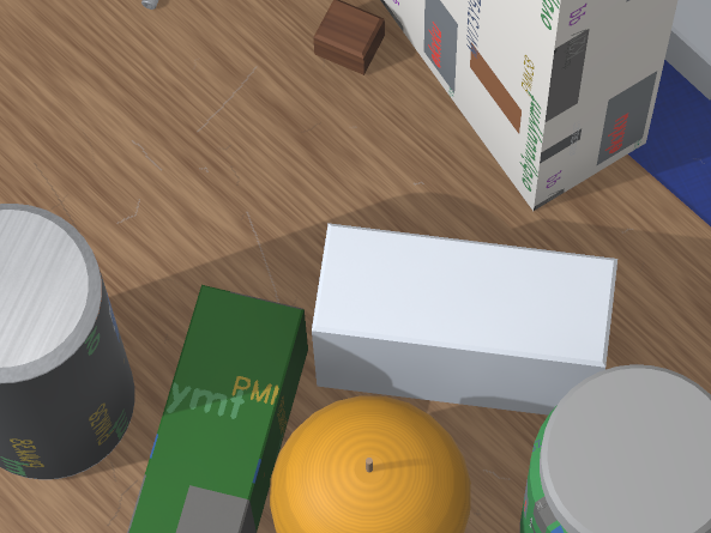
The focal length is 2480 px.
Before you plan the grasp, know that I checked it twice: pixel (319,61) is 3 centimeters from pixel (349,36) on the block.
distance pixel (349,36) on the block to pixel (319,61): 3 centimeters
